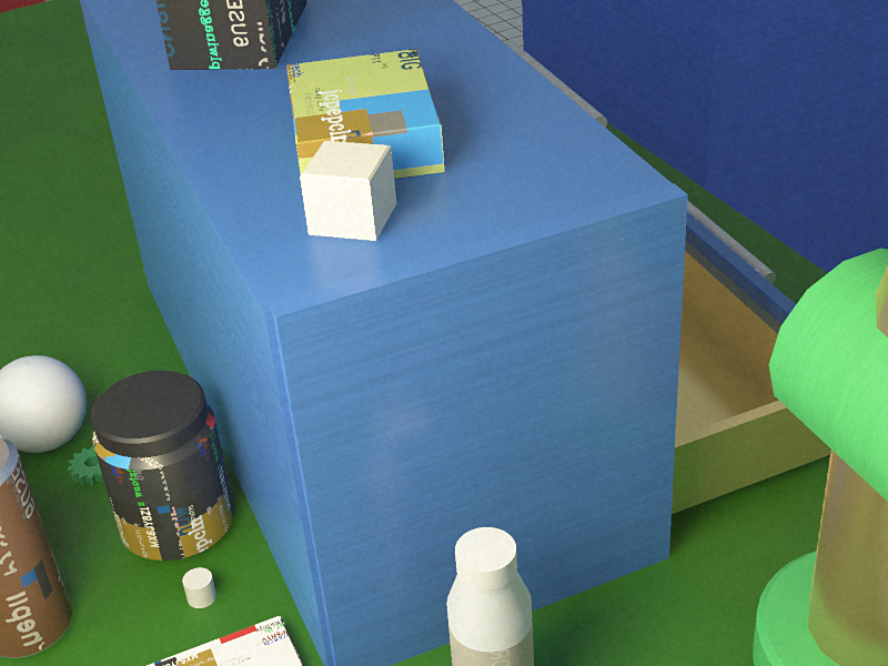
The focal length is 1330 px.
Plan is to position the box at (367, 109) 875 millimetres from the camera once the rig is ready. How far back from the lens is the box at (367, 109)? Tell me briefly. The depth at the box at (367, 109) is 689 millimetres.
